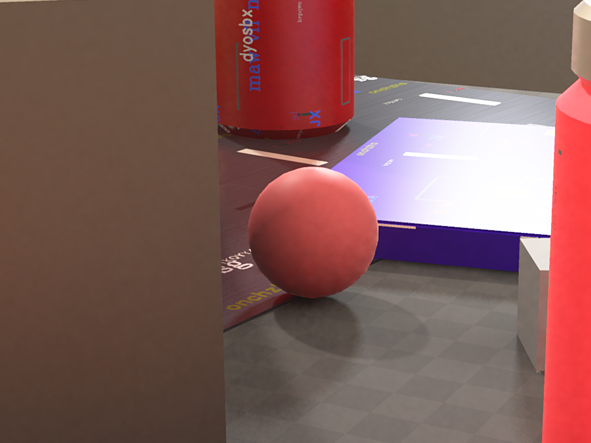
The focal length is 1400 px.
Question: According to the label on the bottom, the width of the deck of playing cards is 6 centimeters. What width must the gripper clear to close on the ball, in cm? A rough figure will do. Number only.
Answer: 4

